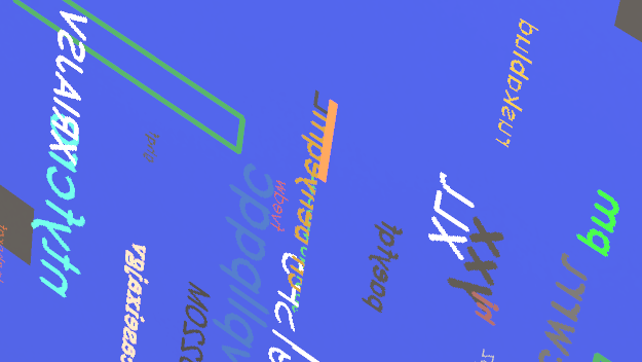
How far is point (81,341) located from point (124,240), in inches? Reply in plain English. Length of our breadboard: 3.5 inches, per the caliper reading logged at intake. Point (81,341) and point (124,240) are 0.9 inches apart.
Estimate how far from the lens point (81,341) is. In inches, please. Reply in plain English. Point (81,341) sits 16.2 inches from the camera.
